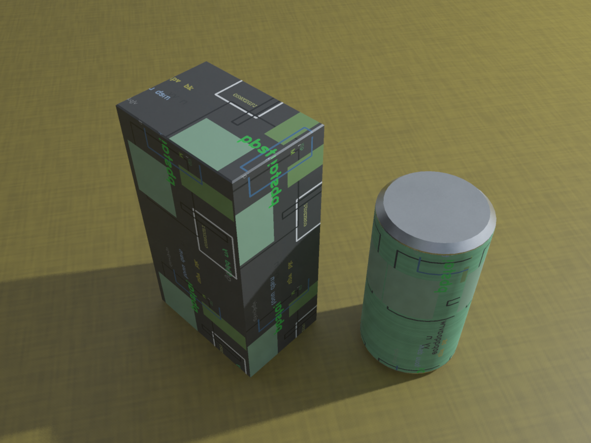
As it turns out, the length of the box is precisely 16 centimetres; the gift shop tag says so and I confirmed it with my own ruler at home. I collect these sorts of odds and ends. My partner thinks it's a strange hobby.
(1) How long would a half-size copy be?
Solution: 8 centimetres
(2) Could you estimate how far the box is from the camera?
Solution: ~24.8 centimetres
